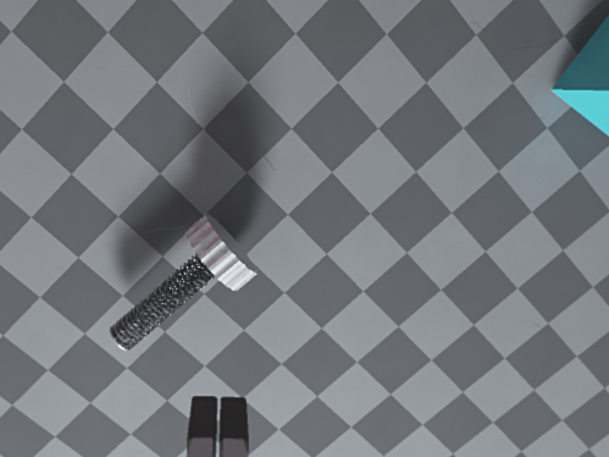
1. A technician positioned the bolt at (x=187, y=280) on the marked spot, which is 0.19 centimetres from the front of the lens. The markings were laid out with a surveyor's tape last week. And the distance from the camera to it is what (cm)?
Roughly 18.5 centimetres. The 0.19 centimetres figure must have the wrong number or unit.
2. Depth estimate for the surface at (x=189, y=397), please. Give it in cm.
21.8 centimetres.
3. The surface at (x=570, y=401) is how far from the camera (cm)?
It's about 25.7 centimetres away.
